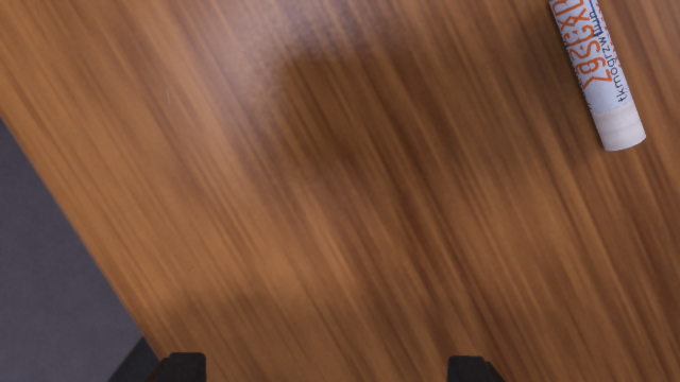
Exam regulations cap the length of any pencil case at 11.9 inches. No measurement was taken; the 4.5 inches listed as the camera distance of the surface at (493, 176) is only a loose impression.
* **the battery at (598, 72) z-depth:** 5.4 inches.
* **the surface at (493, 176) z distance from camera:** 6 inches.
